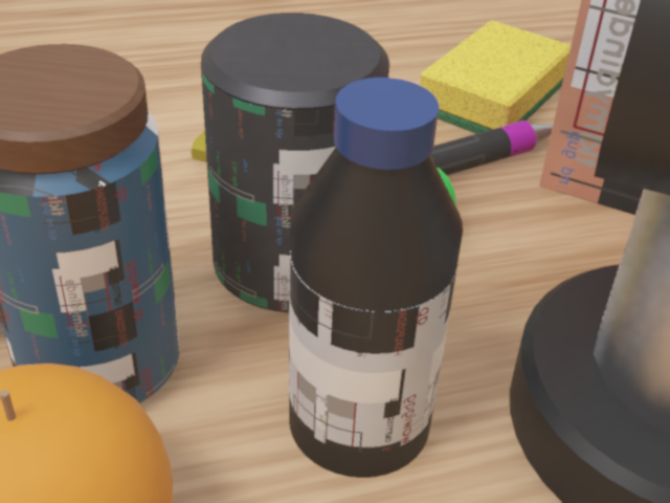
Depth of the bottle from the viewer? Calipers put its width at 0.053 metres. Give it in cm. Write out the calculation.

Actual size = 5.3 cm (from the question)
Opposite edges: (290, 275), (454, 280)
Size in pixels = sqrt((454 - 290)^2 + (280 - 275)^2) = 164 px
Focal length ≈ 900 px
Depth = focal length * actual size / size in pixels = 900 * 5.3 / 164 = 29.1 cm
